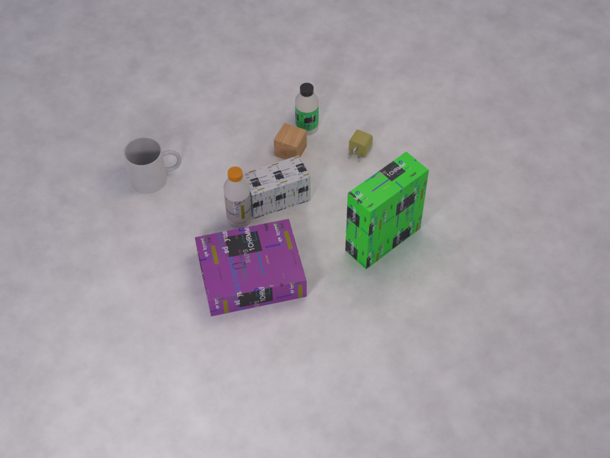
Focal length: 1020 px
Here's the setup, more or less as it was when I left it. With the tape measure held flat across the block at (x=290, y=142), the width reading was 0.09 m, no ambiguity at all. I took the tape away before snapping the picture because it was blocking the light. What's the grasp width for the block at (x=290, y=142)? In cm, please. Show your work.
Actual size = 9.0 cm (given)
So the width is 9.0 cm.
